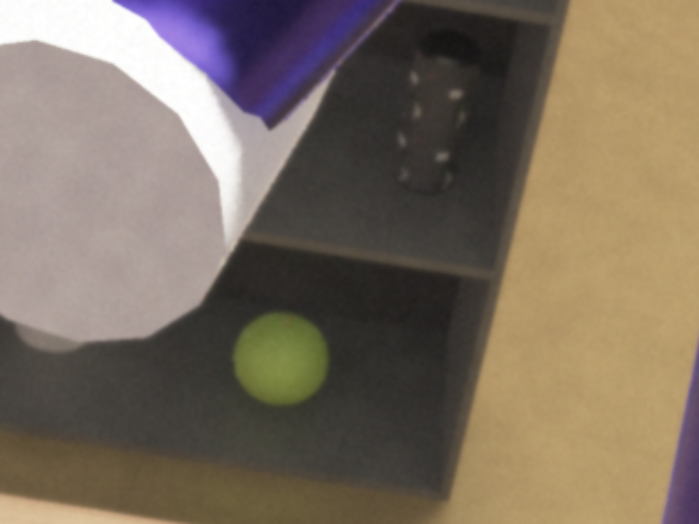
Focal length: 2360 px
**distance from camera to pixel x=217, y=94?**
0.355 m

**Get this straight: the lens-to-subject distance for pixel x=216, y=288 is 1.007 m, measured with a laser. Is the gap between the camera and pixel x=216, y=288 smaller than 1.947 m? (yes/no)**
yes

